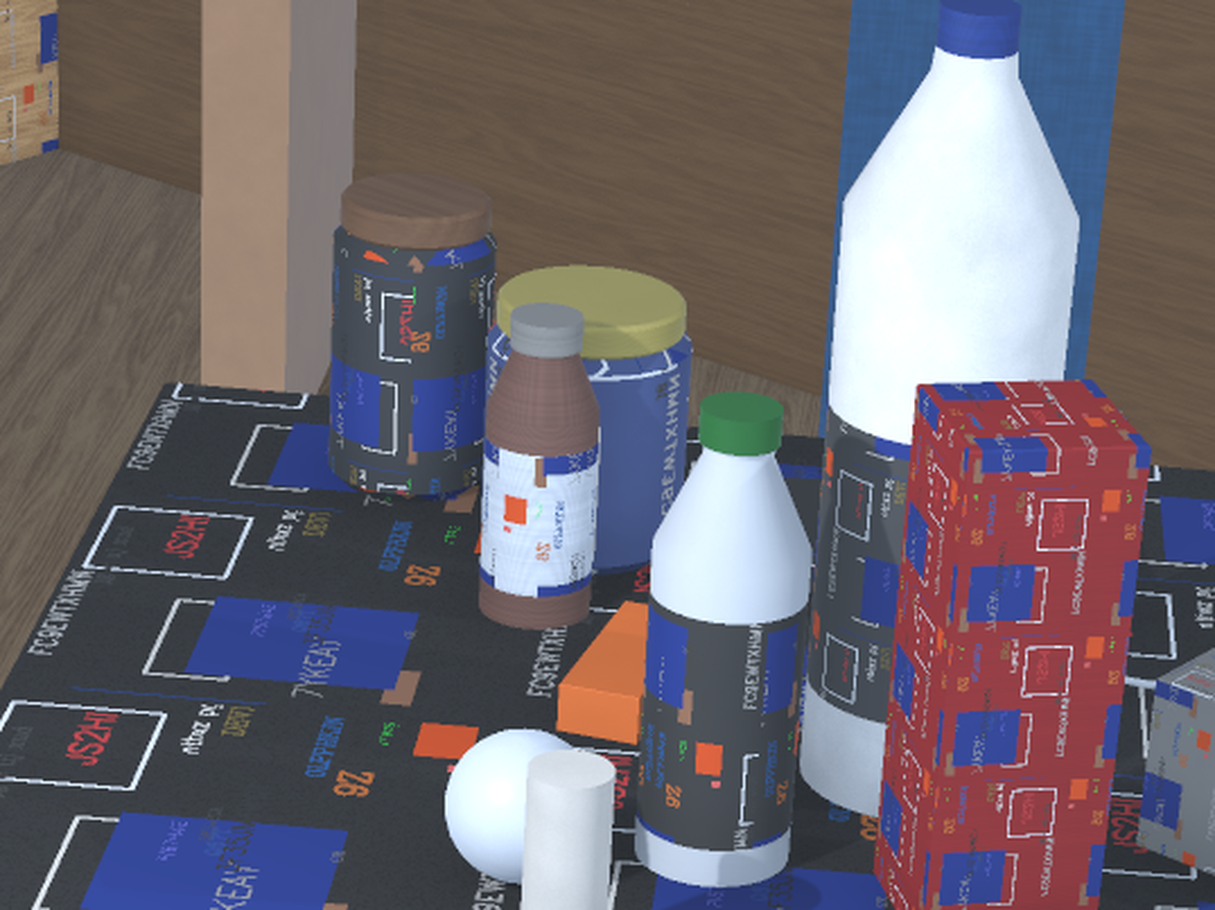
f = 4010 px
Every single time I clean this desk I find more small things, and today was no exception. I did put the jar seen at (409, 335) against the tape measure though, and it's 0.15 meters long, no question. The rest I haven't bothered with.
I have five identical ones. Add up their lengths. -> That comes to 0.75 meters.
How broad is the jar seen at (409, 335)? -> 0.07 meters wide.
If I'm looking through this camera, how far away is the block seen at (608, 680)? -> The depth is 1.67 meters.
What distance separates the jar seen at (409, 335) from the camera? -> It's 1.83 meters away.
